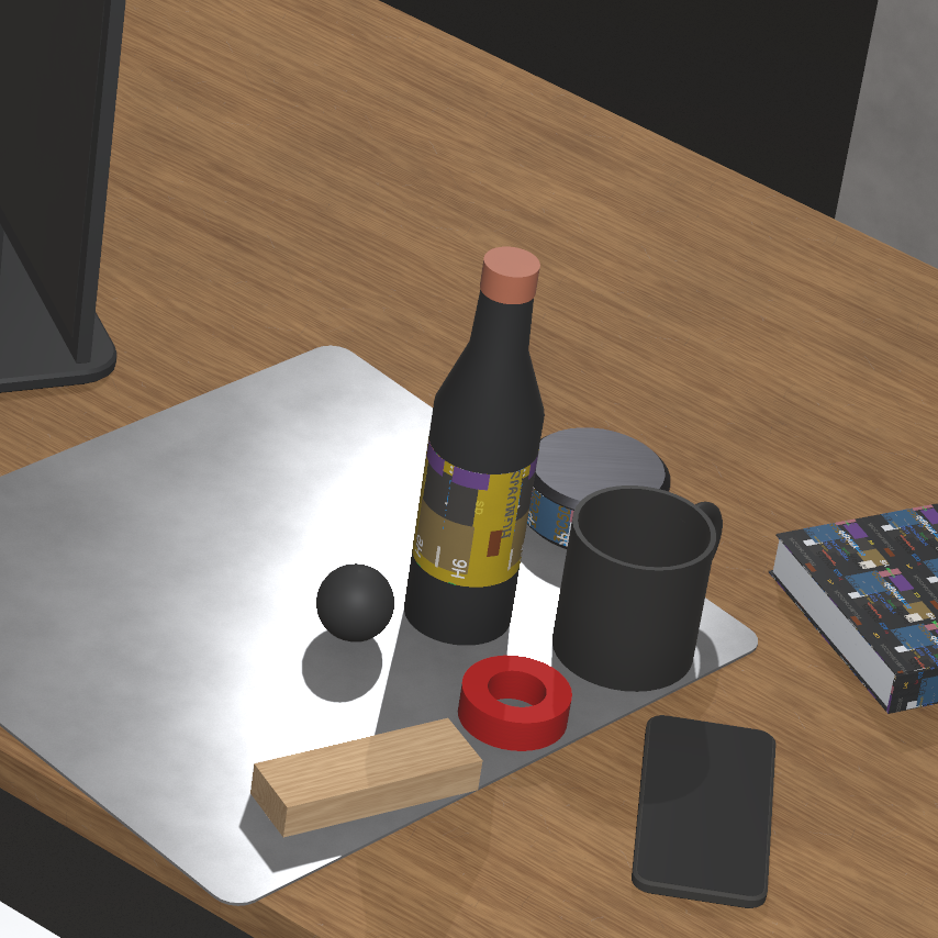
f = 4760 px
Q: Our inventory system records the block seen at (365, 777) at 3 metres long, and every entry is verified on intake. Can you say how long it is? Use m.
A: Roughly 0.12 metres. The 3 metres figure must have the wrong number or unit.
